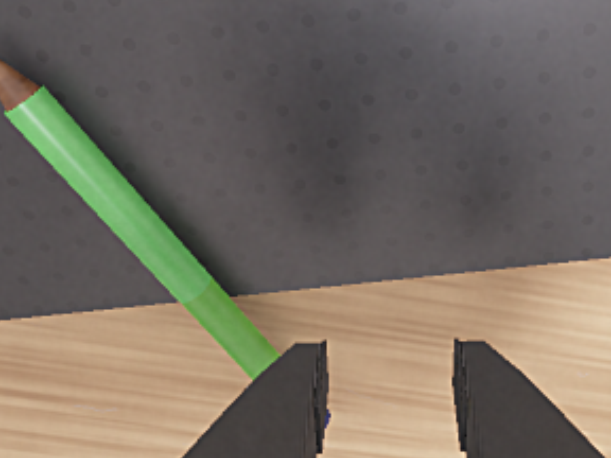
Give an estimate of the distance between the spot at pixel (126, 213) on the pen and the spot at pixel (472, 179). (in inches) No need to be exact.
3 in
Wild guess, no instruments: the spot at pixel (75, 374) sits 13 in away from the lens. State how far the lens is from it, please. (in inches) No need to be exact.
8 in
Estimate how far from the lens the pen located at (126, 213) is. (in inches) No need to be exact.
6 in
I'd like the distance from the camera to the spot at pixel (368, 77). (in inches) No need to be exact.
6 in
